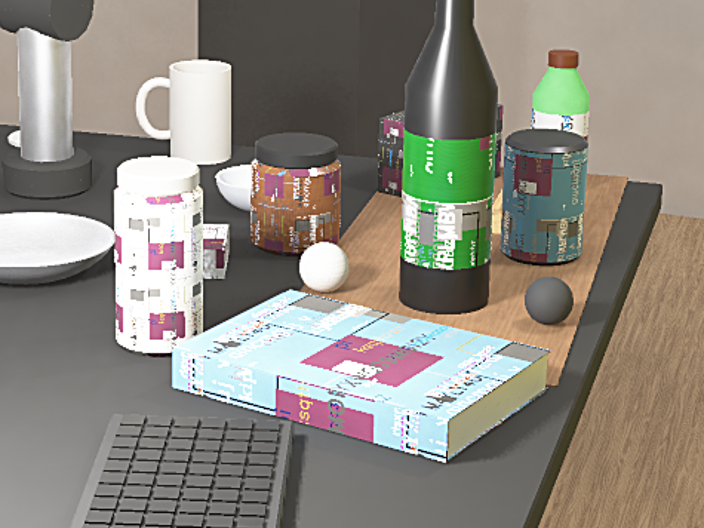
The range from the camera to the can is 1.7 m.
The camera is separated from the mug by 2 m.
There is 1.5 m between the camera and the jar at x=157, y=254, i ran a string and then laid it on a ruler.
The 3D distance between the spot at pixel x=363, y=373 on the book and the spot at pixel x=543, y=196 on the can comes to 0.4 m.
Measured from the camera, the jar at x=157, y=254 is 1.5 m away.
